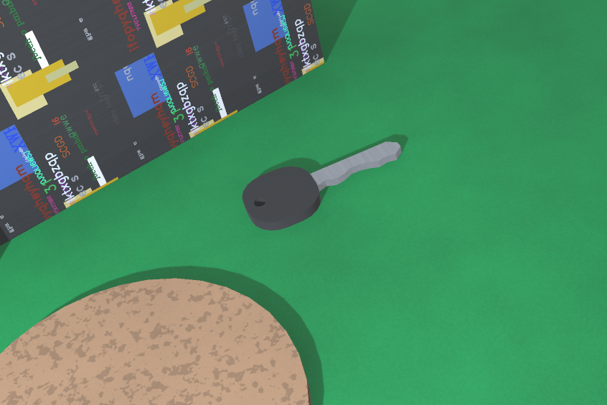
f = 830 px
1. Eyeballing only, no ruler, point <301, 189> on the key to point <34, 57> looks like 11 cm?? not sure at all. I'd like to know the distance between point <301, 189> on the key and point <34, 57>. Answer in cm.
About 9.2 cm
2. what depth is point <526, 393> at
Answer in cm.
About 20.5 cm
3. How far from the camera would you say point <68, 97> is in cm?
About 27 cm
